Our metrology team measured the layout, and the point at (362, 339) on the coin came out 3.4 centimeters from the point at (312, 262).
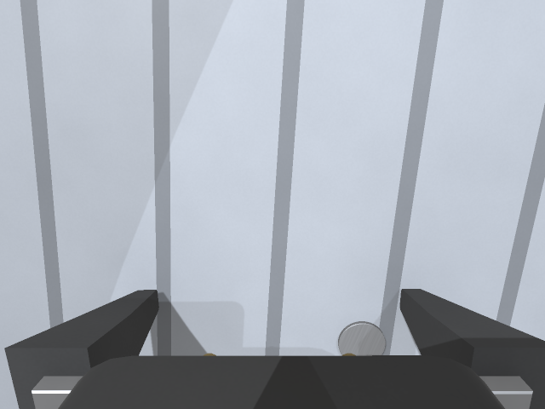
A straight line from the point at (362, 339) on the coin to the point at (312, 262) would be 3.4 centimeters long.
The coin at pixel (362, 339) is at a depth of 12.4 centimeters.
